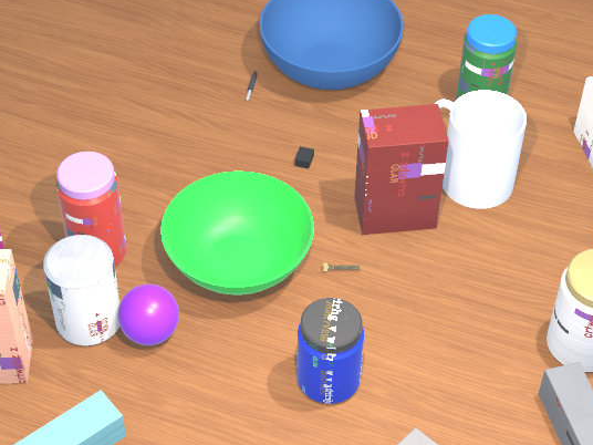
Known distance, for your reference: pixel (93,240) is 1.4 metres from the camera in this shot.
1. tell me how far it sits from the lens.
1.4 metres
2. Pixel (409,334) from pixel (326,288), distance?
0.1 metres
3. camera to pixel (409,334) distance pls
1.5 metres
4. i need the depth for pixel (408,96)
1.7 metres
